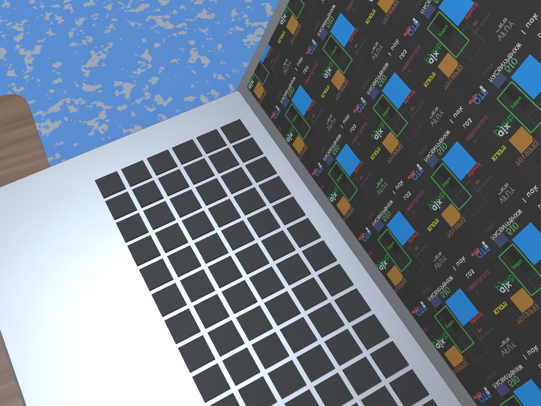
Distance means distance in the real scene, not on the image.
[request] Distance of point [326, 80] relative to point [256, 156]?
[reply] Approximately 75 mm.
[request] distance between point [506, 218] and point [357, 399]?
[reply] Close to 127 mm.
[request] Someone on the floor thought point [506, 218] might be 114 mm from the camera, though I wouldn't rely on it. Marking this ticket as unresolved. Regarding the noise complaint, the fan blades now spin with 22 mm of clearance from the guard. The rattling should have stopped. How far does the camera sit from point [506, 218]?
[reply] Point [506, 218] sits about 299 mm away.
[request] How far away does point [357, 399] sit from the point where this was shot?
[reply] Roughly 335 mm.
